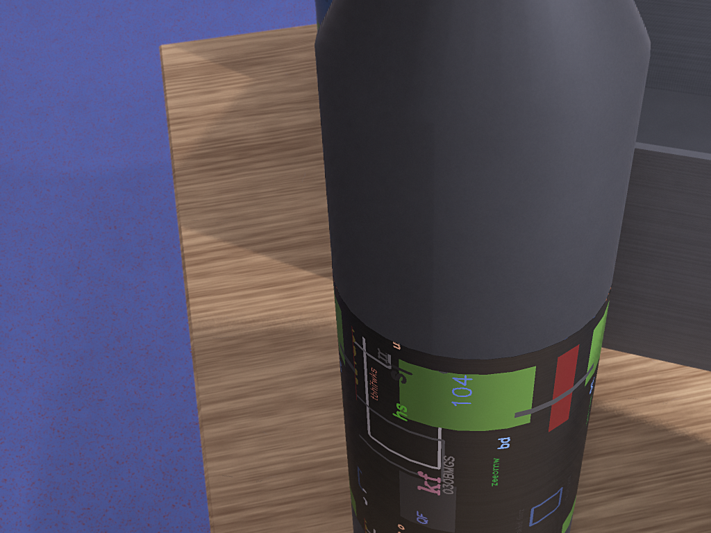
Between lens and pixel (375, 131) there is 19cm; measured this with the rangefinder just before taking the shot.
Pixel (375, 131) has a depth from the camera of 19cm.
